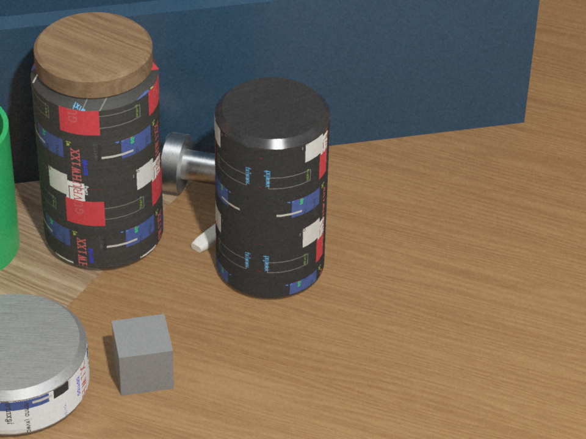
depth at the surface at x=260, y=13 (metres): 1.176
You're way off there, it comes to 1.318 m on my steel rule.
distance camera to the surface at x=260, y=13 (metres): 1.318
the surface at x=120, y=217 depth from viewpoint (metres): 1.269
